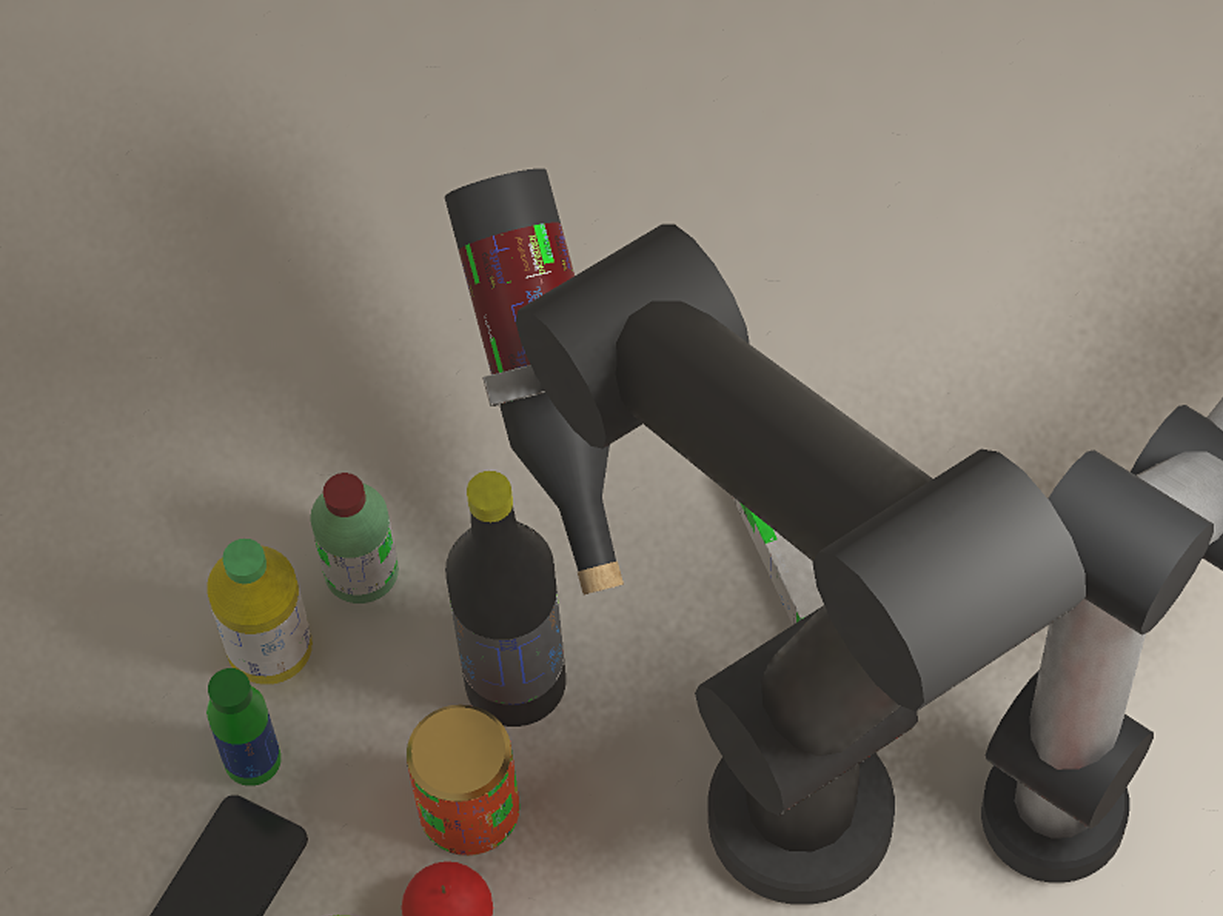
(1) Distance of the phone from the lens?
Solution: 2.33 meters
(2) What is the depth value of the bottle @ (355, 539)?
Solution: 2.36 meters
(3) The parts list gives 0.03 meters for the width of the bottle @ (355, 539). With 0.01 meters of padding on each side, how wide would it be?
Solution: 0.05 meters
